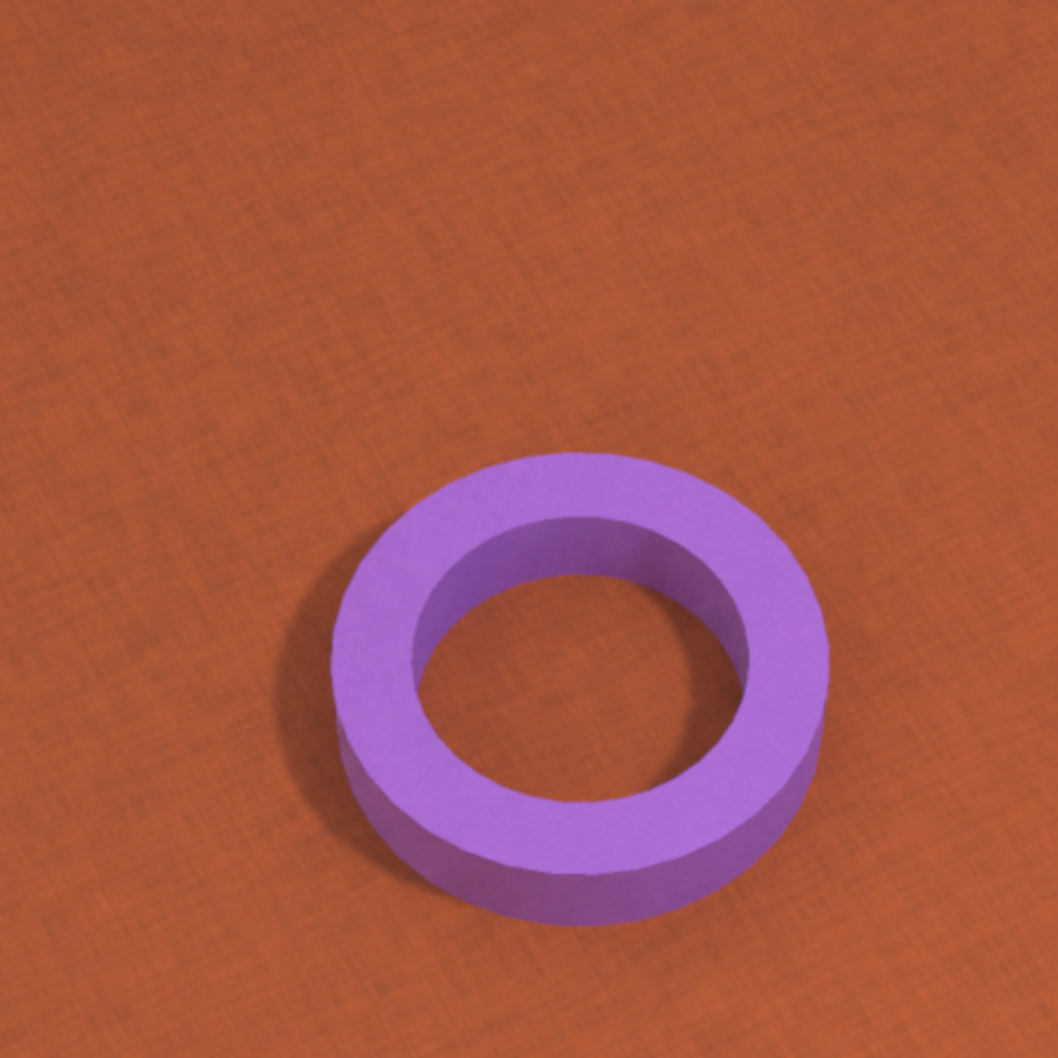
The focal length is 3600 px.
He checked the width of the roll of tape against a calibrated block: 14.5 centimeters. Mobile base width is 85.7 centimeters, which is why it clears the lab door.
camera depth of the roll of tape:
103.2 centimeters
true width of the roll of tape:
14.5 centimeters
